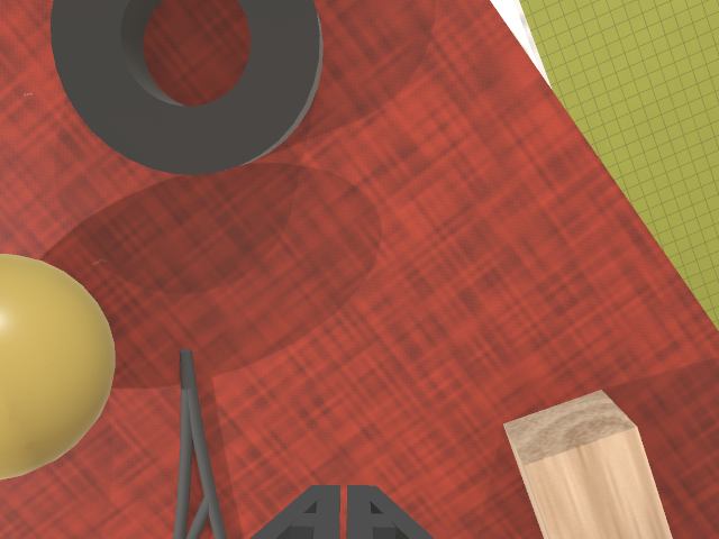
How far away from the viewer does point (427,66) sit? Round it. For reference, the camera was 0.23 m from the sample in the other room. ~0.19 m.
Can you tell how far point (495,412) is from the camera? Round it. ~0.21 m.
